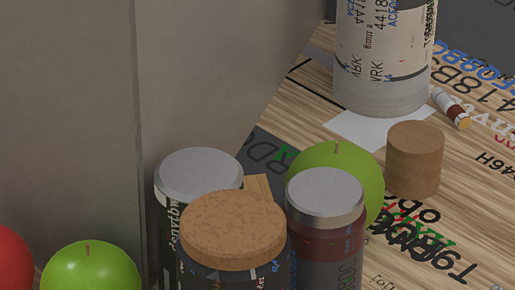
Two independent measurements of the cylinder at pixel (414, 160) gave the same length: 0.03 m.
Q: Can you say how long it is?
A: The answer is 0.03 m.
